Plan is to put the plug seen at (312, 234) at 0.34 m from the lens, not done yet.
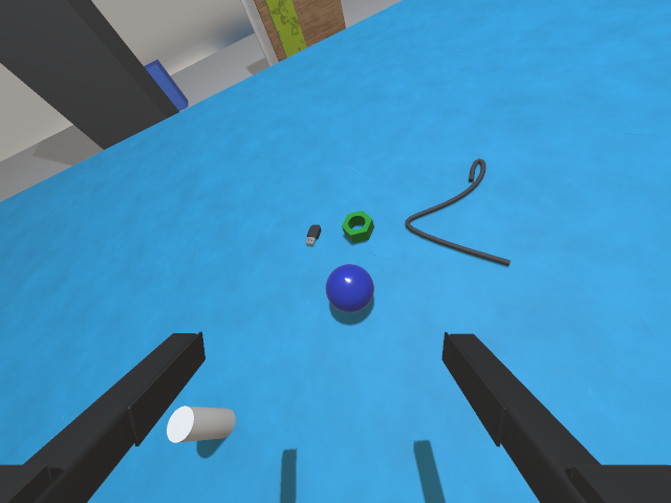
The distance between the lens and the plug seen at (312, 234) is 0.394 m.
